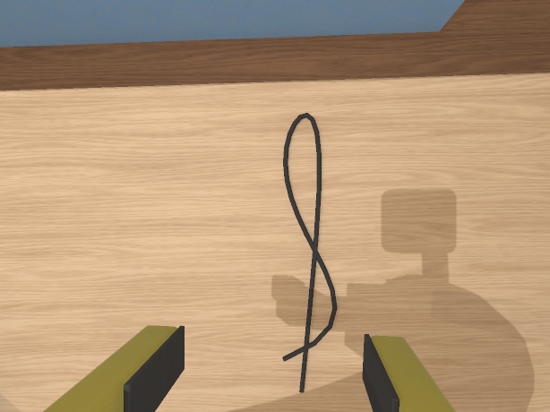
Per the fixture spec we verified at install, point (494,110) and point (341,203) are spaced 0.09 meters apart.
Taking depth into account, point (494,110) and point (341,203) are 0.09 meters apart.
